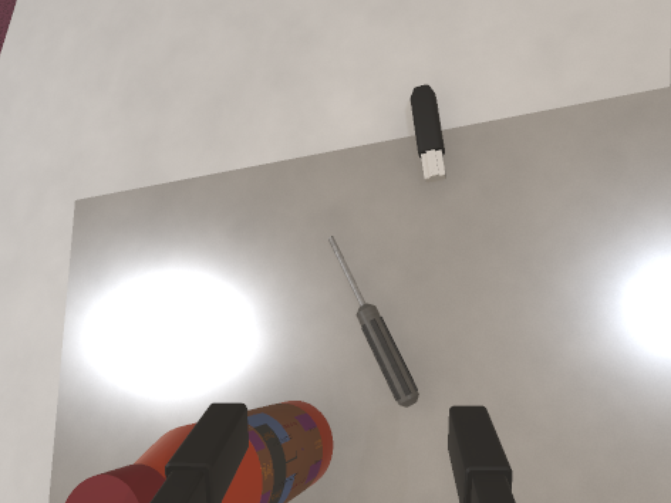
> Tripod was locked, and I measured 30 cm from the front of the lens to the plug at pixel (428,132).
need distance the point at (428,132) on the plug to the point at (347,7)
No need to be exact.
15 cm.
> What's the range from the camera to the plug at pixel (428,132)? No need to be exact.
30 cm.
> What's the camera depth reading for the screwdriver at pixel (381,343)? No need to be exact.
28 cm.
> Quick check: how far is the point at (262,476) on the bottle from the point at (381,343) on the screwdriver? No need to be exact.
10 cm.
